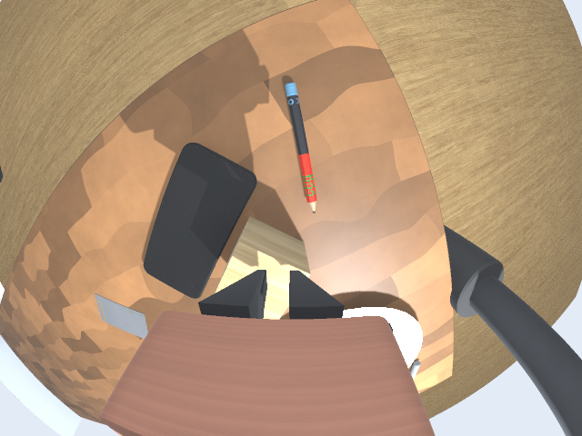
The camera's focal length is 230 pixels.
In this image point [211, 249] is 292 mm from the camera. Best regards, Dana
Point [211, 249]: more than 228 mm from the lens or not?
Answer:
yes
